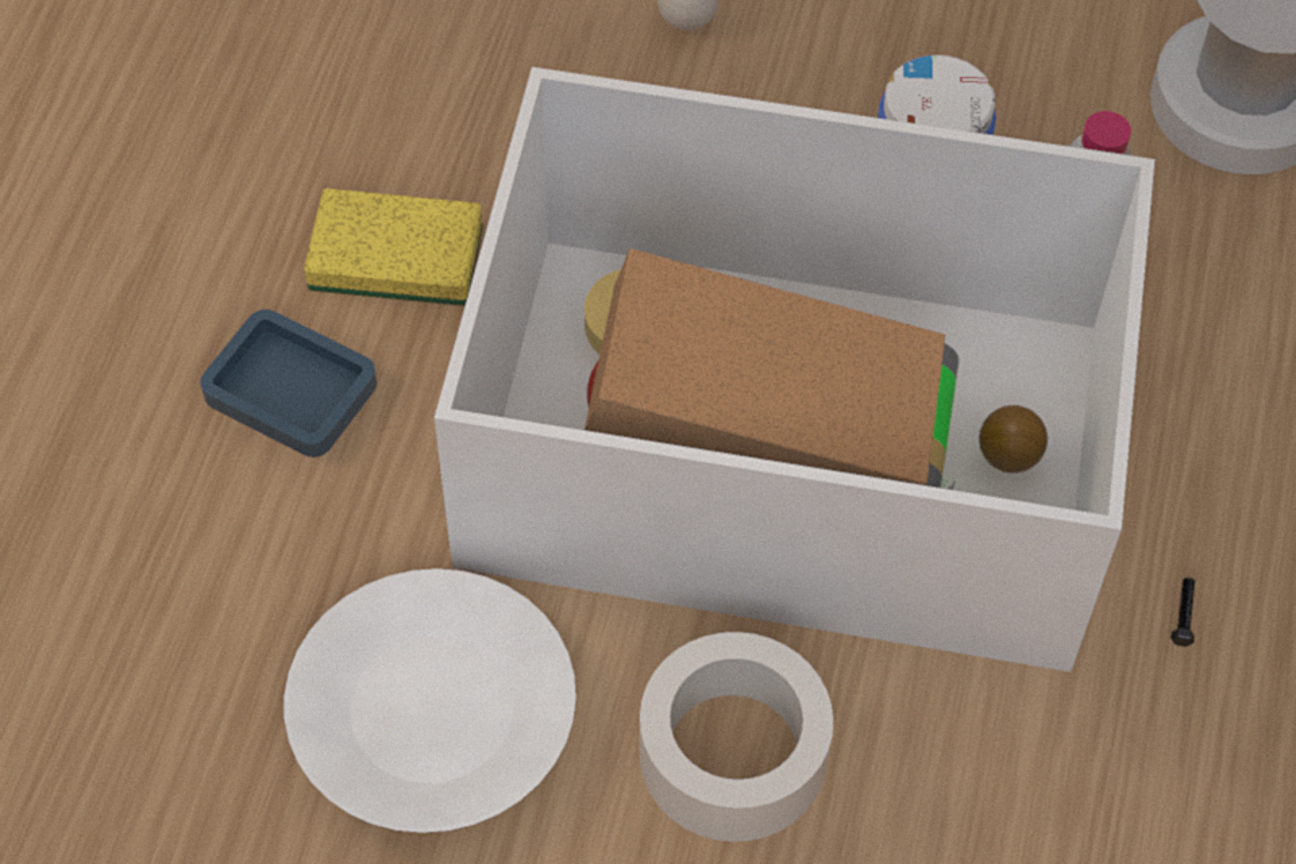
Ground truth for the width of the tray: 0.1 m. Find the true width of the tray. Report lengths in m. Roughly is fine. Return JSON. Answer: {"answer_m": 0.1}
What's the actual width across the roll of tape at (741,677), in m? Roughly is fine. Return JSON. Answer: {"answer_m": 0.1}
